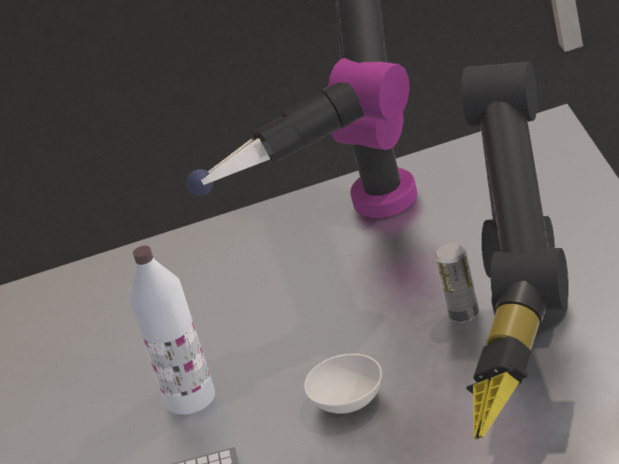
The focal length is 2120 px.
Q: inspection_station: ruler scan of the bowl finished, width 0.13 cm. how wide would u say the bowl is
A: That 0.13 cm doesn't fit this picture. I'd estimate 0.13 meters.
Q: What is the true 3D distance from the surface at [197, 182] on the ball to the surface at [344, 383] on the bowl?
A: It's about 0.42 meters.
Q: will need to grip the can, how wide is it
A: About 0.05 meters.
